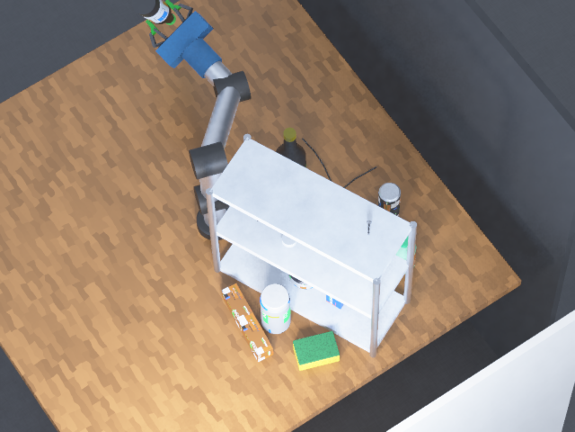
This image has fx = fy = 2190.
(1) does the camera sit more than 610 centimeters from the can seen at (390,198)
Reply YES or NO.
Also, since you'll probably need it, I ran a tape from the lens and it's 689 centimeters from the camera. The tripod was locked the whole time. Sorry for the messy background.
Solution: YES
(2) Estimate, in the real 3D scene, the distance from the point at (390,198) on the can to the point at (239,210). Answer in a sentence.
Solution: A string stretched from the point at (390,198) on the can to the point at (239,210) would measure 62 centimeters.
